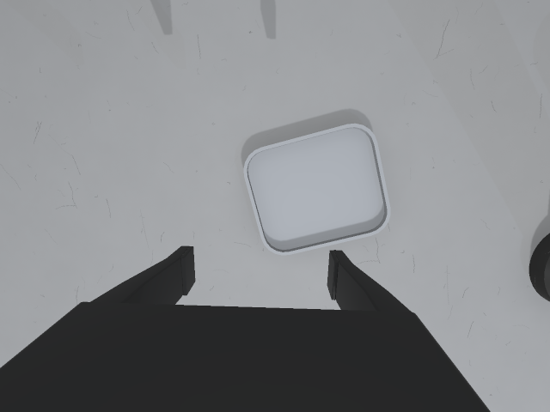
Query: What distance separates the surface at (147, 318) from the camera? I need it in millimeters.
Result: 81 mm
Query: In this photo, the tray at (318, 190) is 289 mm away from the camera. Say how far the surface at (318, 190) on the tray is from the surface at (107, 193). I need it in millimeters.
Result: 230 mm
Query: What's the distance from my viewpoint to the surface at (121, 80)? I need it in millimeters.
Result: 283 mm
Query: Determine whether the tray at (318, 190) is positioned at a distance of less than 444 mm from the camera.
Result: yes
